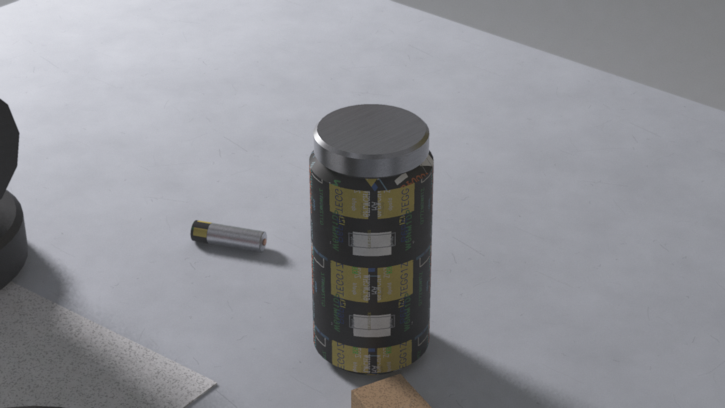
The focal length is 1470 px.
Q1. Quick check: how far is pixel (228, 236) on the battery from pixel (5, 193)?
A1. 5.9 inches

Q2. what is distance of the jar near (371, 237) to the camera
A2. 31.8 inches

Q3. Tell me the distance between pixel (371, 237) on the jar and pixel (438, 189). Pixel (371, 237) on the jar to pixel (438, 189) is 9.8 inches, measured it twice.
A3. 9.8 inches

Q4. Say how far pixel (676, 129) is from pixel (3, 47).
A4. 22.5 inches

